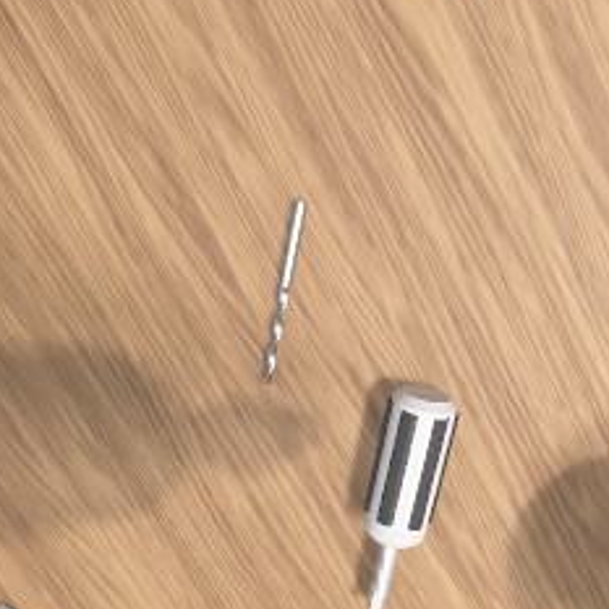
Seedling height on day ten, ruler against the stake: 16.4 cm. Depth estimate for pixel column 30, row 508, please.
35.2 cm
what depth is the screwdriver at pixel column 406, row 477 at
29.3 cm
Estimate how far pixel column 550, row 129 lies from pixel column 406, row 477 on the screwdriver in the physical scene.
13.1 cm
